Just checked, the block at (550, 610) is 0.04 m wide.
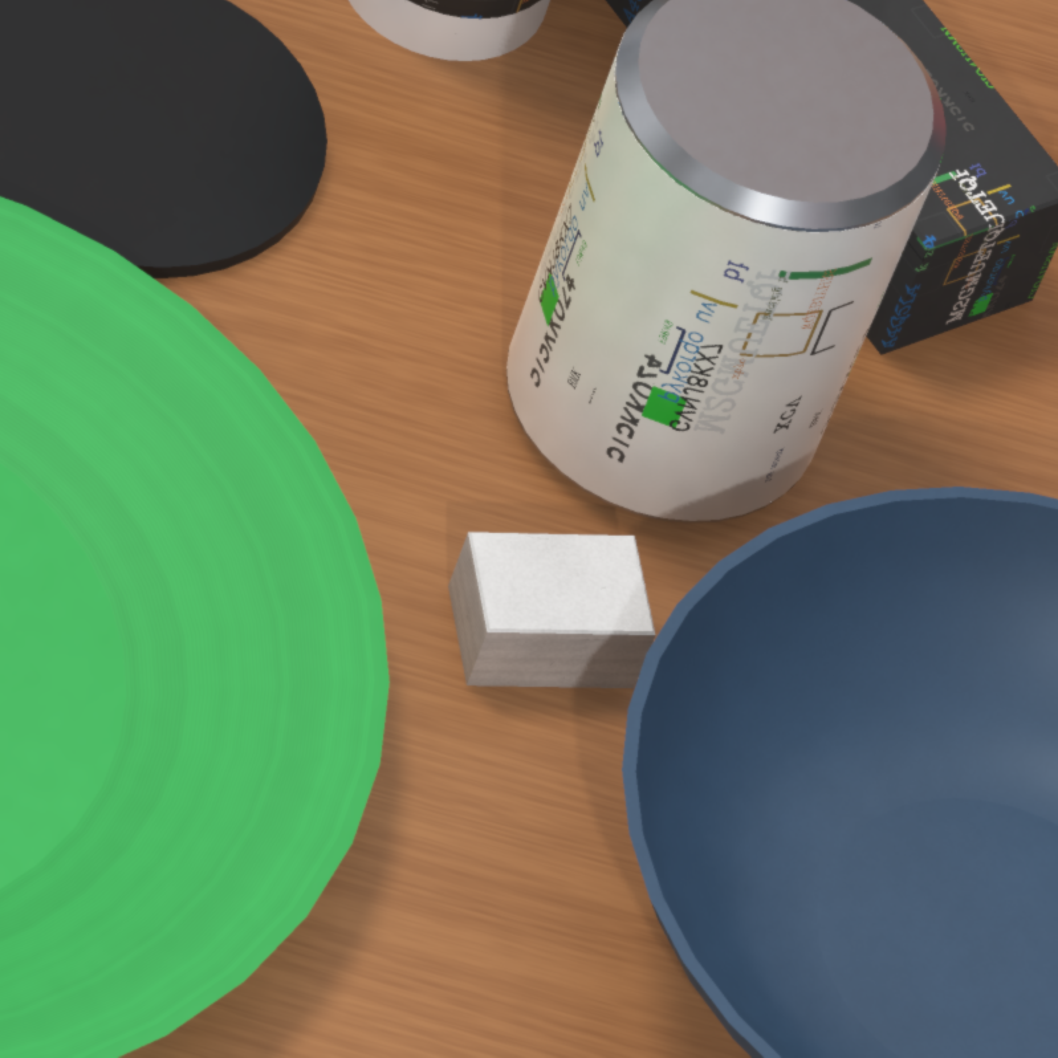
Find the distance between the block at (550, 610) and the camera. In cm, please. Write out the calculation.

Real span = 4.0 cm (from the question)
Edges: (452, 608), (649, 611)
Apparent span = √((649 - 452)² + (611 - 608)²) = 197 px
Focal length ≈ 5930 px
Depth = focal length × real span / apparent span = 5930 × 4.0 / 197 = 120.4 cm
